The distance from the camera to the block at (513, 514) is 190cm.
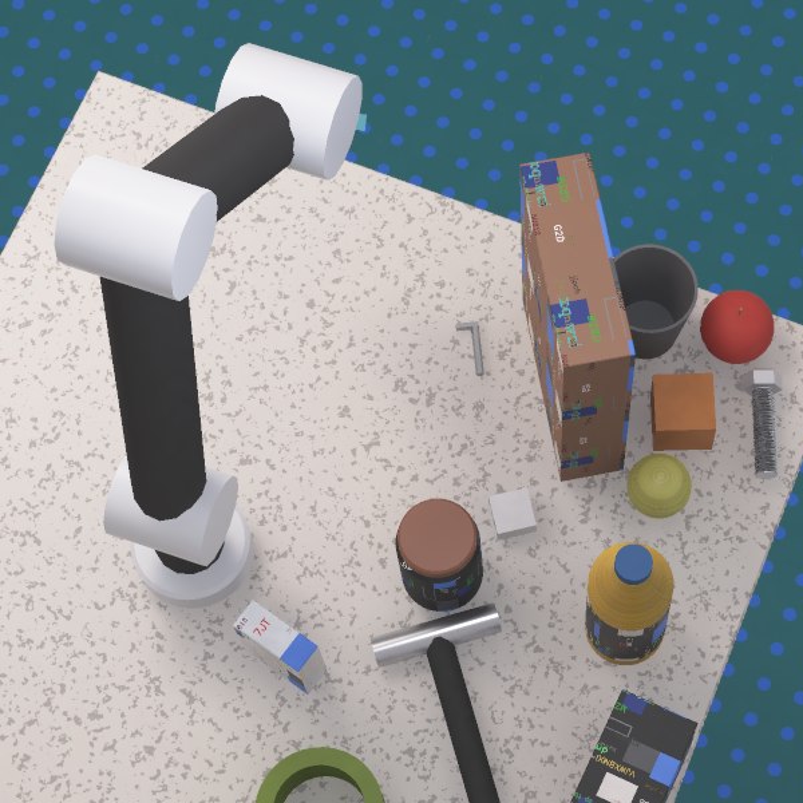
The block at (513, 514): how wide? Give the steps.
Depth = 190.0 cm, as given
Edges: (492, 518), (531, 509)
Size in the image = √((531 − 492)² + (518 − 509)²) = 40 px
Focal length ≈ 2200 px
Physical size = depth × size in the image / focal length = 190.0 × 40 / 2200 = 3.5 cm
